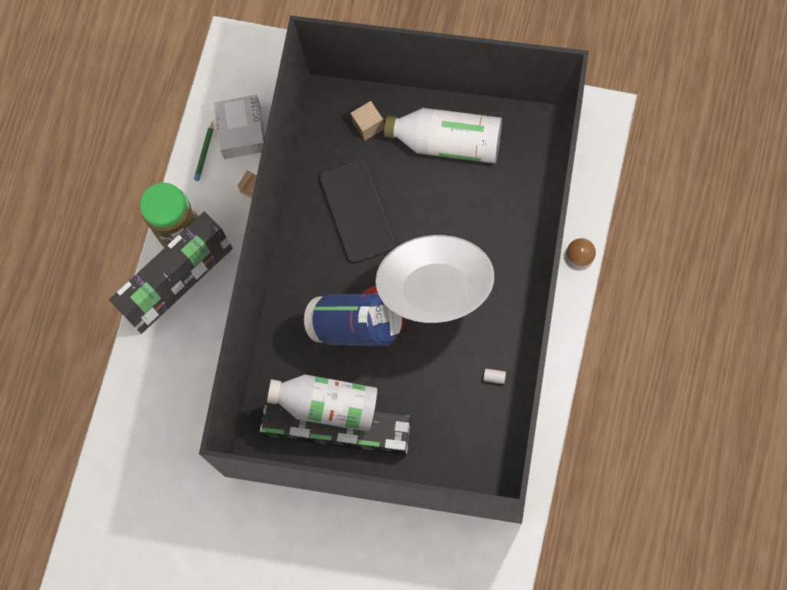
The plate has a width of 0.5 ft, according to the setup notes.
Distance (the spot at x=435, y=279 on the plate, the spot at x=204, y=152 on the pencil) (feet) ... 1.4
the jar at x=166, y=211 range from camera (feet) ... 6.3
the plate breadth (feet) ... 0.5
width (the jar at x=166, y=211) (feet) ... 0.2
